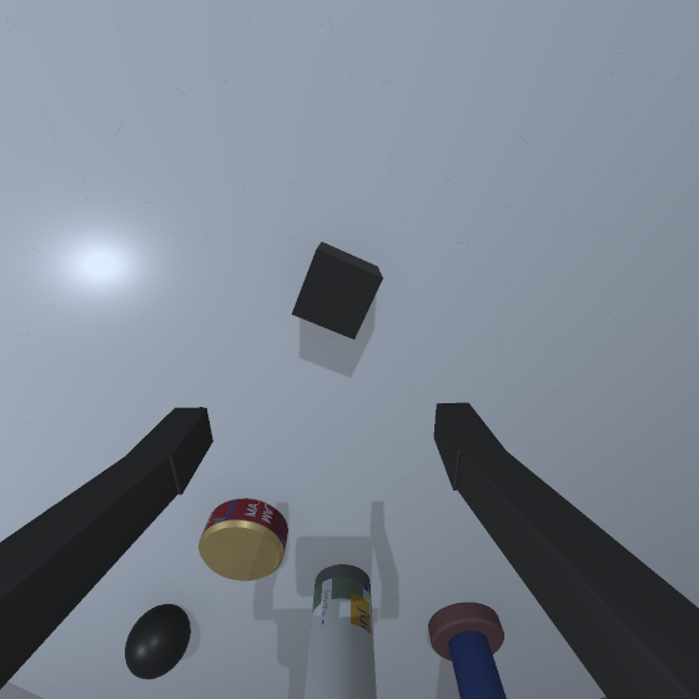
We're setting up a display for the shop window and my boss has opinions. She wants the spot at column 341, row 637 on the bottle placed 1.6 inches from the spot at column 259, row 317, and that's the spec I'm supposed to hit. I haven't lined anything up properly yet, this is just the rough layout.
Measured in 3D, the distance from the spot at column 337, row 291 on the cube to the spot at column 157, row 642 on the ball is 17 inches.
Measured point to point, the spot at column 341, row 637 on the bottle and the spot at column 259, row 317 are 12.3 inches apart.
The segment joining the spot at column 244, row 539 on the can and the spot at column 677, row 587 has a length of 20.1 inches.
